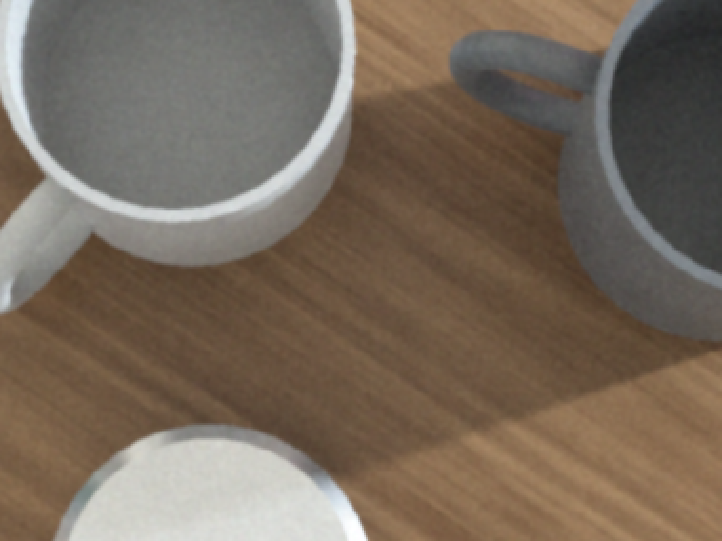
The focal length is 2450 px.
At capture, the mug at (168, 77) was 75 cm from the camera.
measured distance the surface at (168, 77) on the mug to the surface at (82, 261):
6 cm.
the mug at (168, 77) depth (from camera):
75 cm.
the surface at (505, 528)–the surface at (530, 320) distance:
6 cm.
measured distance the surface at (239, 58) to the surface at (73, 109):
5 cm.
